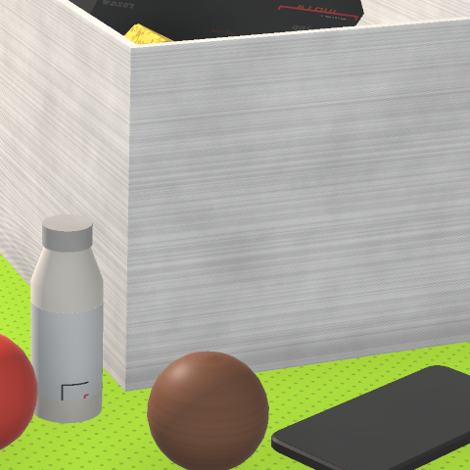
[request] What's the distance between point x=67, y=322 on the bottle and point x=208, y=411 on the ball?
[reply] ~11.7 cm
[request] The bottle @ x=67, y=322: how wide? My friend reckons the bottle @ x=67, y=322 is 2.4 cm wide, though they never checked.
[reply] ~4.2 cm
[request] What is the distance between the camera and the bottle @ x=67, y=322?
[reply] ~110.9 cm
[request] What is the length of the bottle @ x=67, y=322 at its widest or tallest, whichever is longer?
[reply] ~12.5 cm
